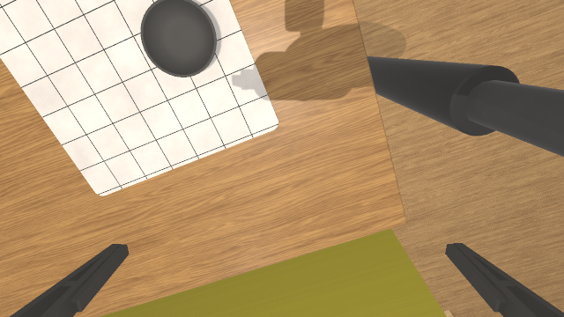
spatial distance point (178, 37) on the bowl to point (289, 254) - 0.357 m
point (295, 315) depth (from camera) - 0.555 m
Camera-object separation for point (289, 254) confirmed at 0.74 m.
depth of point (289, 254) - 0.74 m
